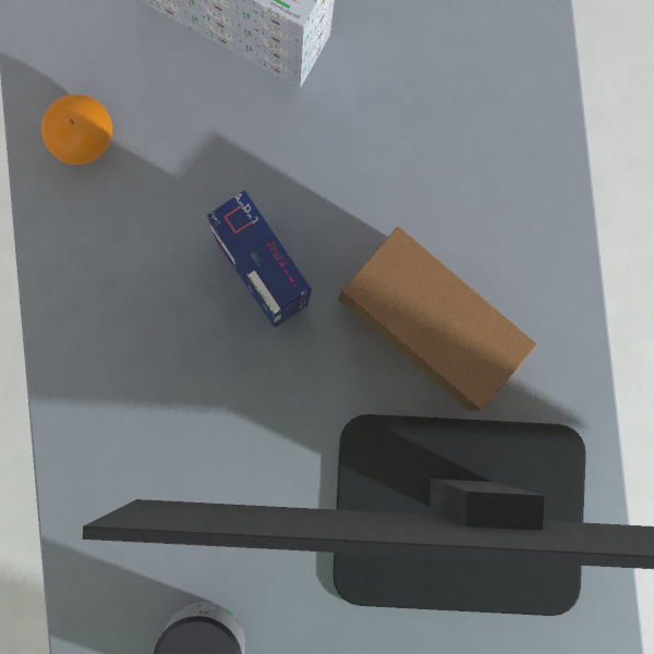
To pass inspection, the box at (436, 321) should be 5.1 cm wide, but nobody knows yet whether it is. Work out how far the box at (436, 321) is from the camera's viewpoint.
130.1 cm
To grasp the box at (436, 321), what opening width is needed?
8 cm
